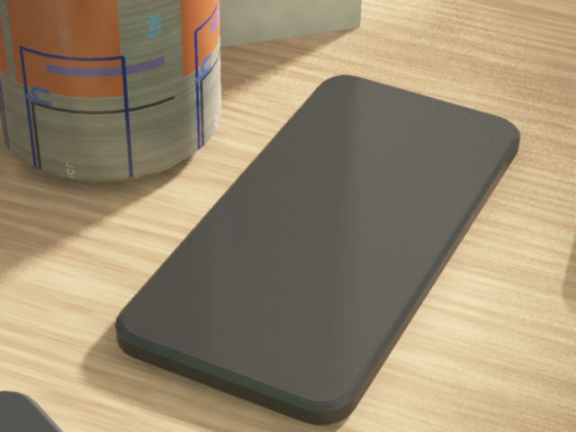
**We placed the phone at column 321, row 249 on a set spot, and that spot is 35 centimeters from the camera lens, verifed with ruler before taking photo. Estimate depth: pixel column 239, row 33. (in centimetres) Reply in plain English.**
Relative to the camera, pixel column 239, row 33 sits at a depth of 43.4 centimeters.

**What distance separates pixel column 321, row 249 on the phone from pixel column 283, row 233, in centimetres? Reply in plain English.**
A string stretched from pixel column 321, row 249 on the phone to pixel column 283, row 233 would measure 1.1 centimeters.

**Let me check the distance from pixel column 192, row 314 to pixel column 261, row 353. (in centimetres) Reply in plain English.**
Between pixel column 192, row 314 and pixel column 261, row 353, the distance is 2.1 centimeters.

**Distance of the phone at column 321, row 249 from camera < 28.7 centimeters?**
no

